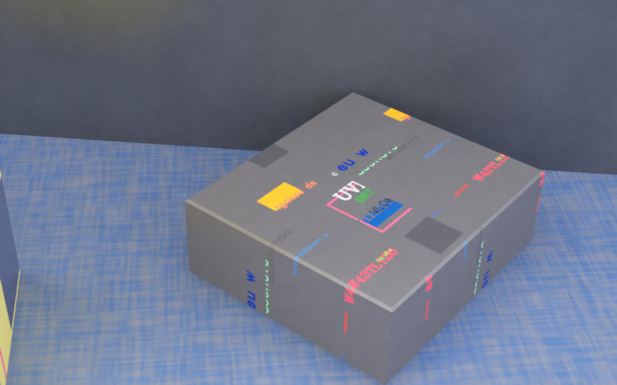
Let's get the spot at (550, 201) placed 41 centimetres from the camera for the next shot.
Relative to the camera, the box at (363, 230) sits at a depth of 29.8 centimetres.
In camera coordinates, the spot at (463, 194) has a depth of 31.3 centimetres.
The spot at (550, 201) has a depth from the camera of 36.1 centimetres.
